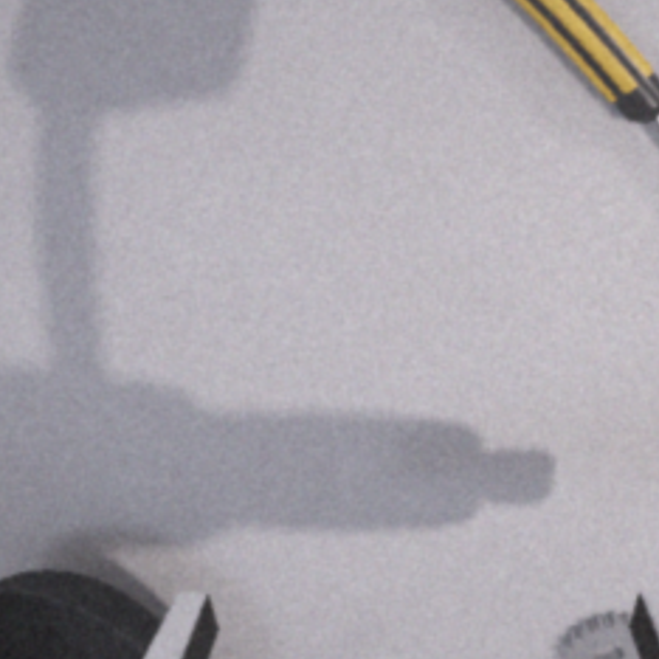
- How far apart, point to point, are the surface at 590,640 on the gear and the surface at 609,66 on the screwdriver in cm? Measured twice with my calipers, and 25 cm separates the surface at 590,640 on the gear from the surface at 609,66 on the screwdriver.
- 25 cm
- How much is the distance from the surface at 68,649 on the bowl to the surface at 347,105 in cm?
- 33 cm
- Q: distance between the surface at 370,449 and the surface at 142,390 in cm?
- 10 cm
